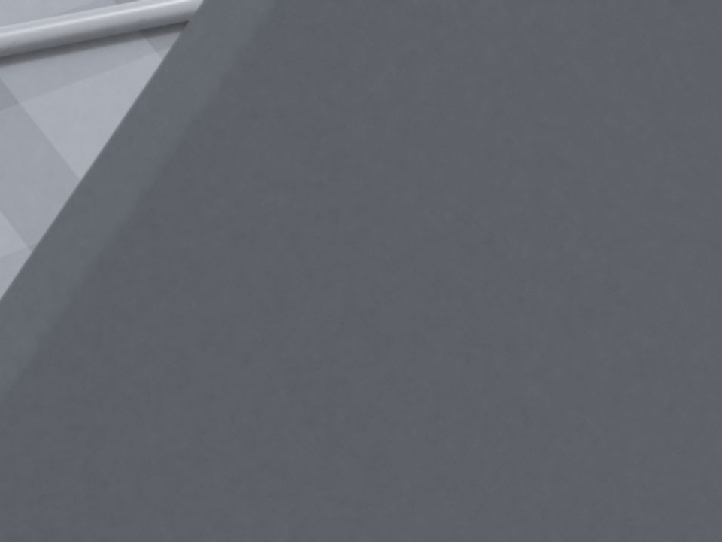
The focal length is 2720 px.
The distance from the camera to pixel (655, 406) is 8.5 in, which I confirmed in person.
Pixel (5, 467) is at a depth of 9.9 in.
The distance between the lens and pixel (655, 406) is 8.5 in.
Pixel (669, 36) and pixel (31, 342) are 2.7 in apart.
